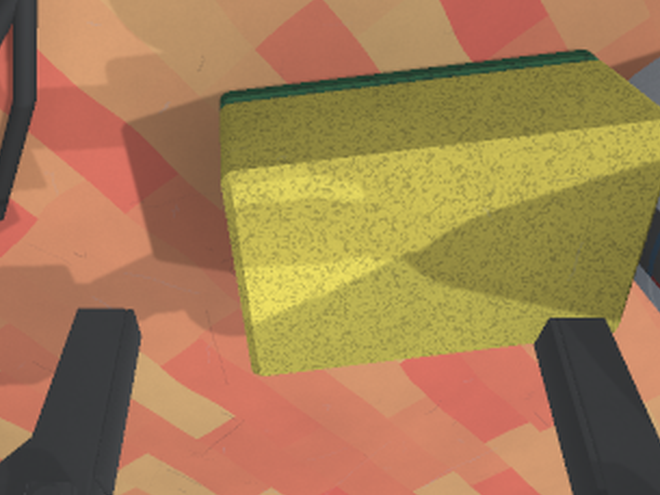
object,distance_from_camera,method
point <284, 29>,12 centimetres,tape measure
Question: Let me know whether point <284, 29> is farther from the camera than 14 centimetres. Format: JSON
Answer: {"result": false}

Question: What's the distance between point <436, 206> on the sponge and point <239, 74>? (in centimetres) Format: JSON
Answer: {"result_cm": 5}

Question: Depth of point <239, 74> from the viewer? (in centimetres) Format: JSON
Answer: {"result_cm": 12}

